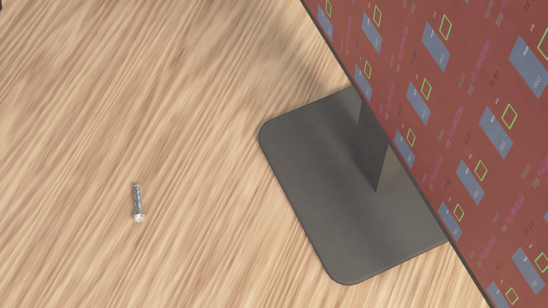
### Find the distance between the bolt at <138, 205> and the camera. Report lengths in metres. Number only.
0.838

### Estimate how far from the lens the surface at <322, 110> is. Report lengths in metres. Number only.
0.891

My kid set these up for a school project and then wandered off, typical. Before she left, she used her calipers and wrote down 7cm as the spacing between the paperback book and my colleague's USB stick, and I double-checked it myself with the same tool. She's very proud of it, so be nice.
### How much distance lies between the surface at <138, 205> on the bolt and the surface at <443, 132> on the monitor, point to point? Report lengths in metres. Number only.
0.386

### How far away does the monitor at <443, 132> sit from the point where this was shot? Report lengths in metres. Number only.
0.584

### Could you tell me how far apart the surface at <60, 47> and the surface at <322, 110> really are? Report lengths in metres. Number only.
0.342

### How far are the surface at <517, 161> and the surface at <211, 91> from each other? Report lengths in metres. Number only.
0.492

